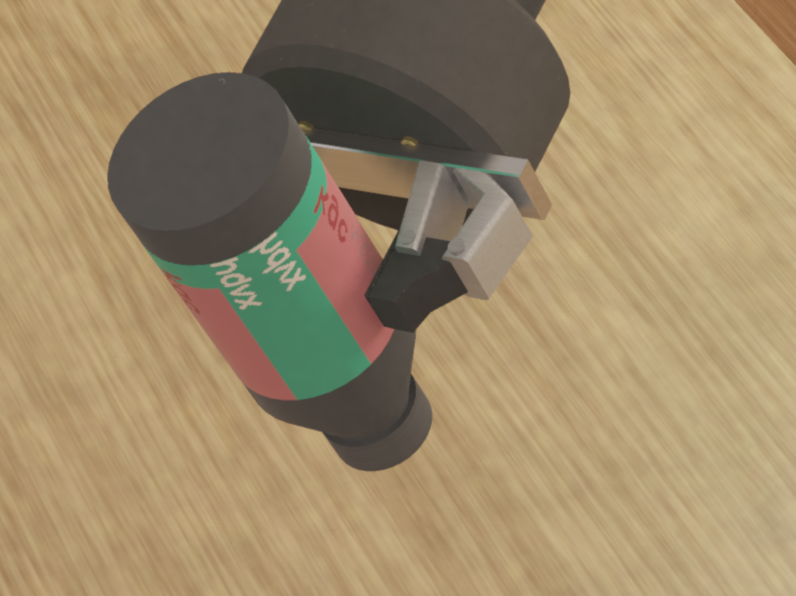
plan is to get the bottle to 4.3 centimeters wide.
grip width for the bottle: 4.9 centimeters
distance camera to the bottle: 74.5 centimeters
